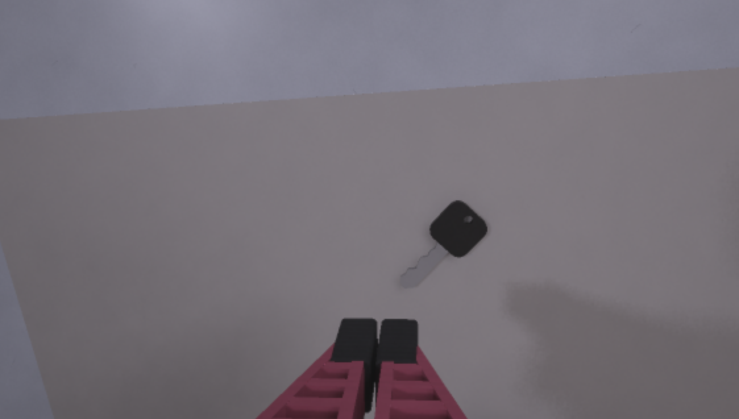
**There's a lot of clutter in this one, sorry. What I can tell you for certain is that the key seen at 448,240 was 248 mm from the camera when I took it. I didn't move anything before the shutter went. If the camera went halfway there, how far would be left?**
124 mm

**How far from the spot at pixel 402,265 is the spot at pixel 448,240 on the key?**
about 26 mm

